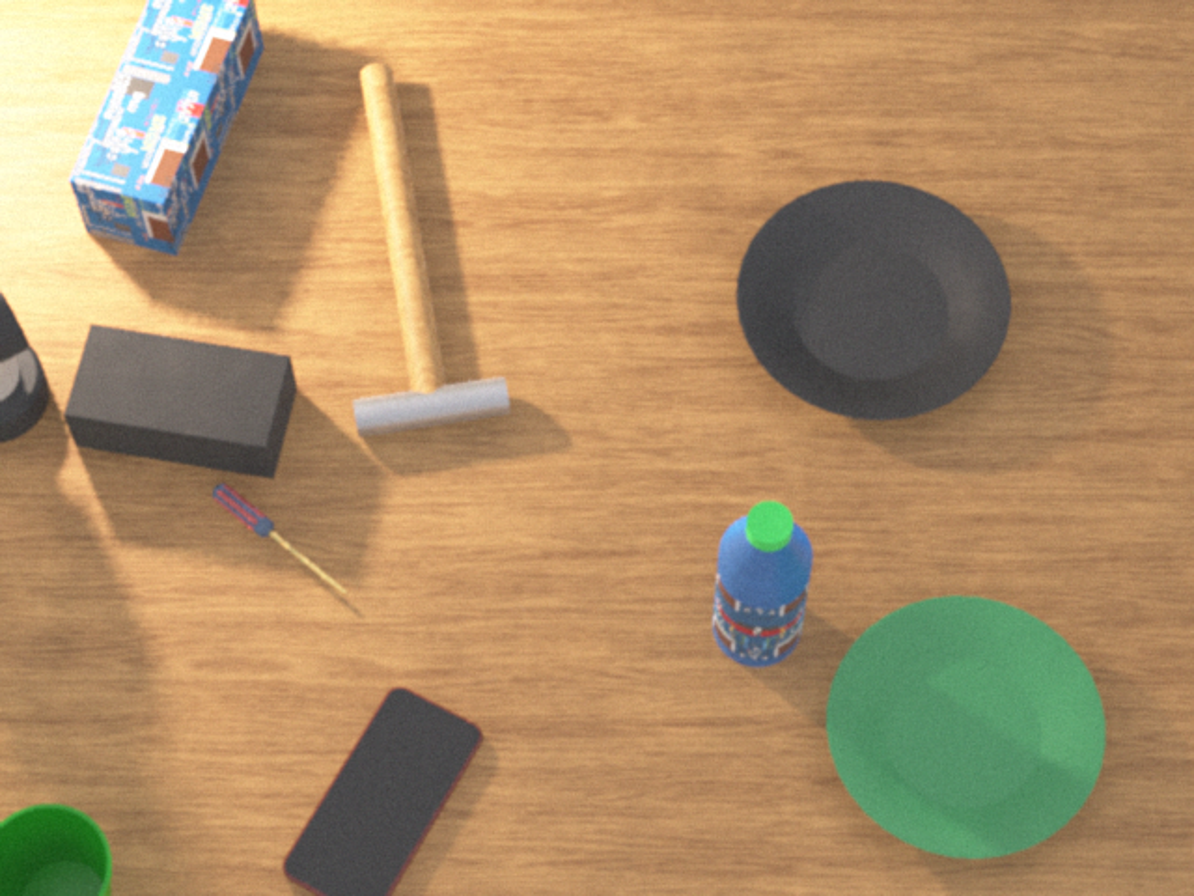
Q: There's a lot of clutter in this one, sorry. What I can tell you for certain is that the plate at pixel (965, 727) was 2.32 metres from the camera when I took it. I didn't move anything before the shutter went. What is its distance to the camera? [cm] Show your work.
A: Depth = 232.0 cm (from the question)
No estimate is needed, so the answer is 232.0 cm.
